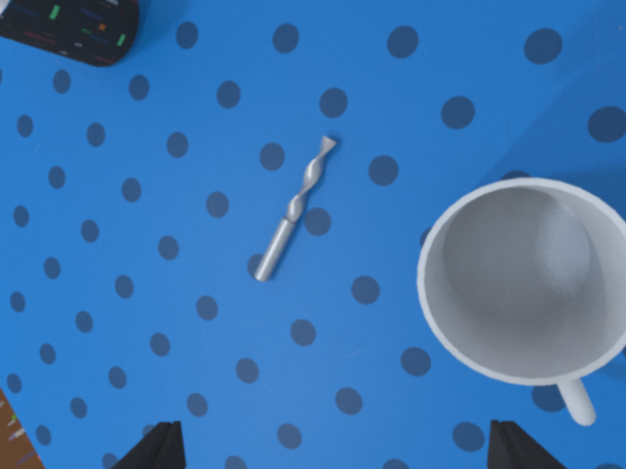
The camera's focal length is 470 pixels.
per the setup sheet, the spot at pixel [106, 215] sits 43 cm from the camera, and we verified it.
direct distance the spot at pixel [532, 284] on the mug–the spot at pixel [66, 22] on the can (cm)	37
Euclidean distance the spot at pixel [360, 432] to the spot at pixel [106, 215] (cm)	29.1
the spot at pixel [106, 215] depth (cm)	43
